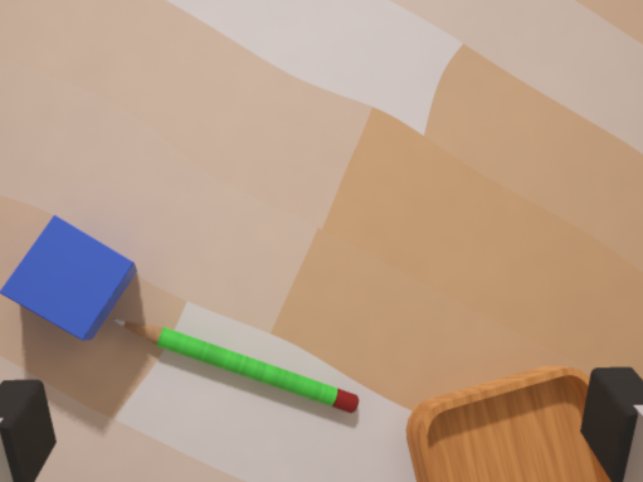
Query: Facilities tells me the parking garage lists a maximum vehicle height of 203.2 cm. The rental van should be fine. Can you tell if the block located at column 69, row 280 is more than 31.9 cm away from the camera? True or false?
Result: False
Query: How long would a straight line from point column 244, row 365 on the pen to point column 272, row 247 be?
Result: Roughly 5.1 cm.
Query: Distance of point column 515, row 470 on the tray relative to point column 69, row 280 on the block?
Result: 20.1 cm or so.
